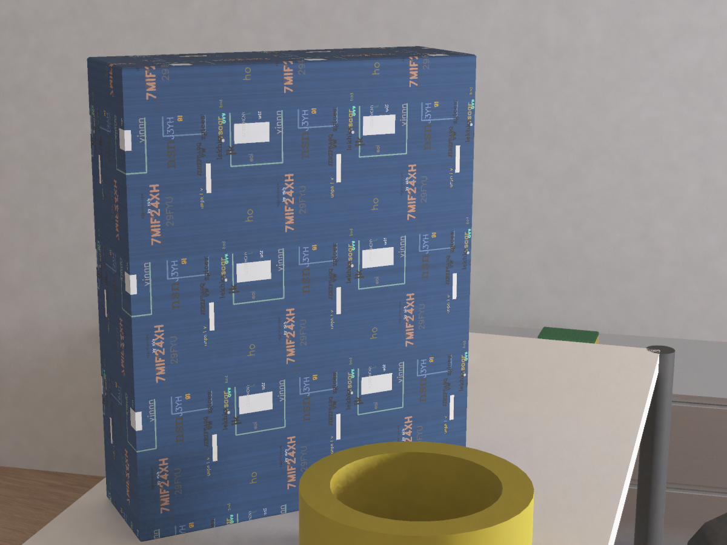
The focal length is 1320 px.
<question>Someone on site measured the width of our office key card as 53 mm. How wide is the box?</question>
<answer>Something like 188 mm.</answer>
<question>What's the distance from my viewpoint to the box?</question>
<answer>Estimated at 629 mm.</answer>
